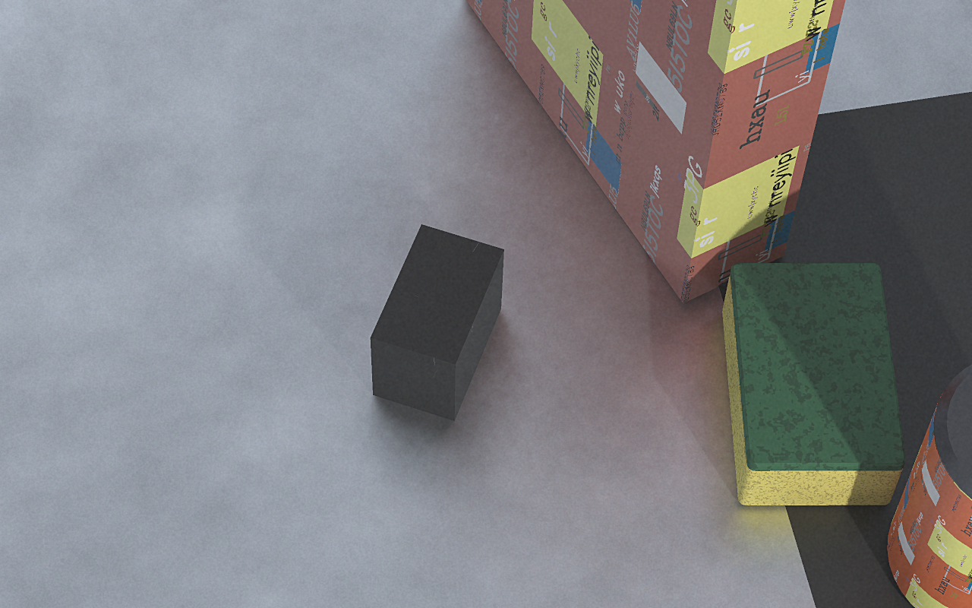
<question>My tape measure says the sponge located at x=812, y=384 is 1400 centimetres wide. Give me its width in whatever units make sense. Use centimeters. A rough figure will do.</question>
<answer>I think there's been a mix-up: it looks like 7 centimetres, not 1400 centimetres.</answer>
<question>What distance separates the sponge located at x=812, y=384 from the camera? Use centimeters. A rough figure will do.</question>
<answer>92 centimetres.</answer>
